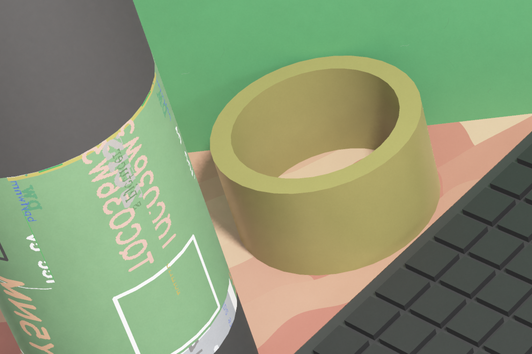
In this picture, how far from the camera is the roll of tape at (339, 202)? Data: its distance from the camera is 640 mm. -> The roll of tape at (339, 202) is at a depth of 640 mm.
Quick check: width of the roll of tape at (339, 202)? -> Edge to edge, the roll of tape at (339, 202) spans 92 mm.
